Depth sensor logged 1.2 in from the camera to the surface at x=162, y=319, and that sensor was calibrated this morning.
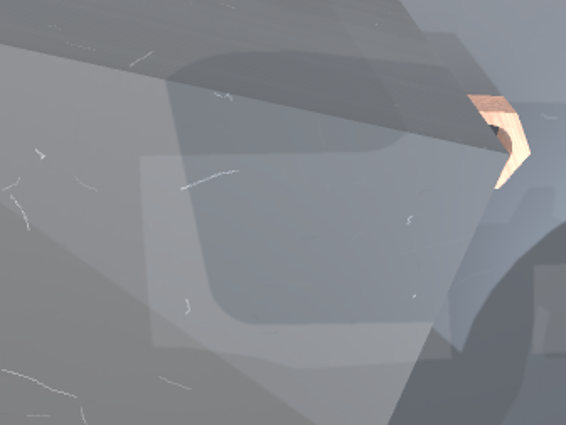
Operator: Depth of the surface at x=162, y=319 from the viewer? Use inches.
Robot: 1.2 in
